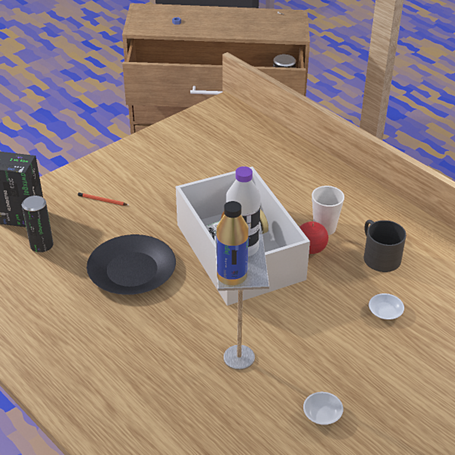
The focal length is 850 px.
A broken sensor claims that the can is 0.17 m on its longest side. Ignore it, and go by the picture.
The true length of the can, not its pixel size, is 0.14 m.
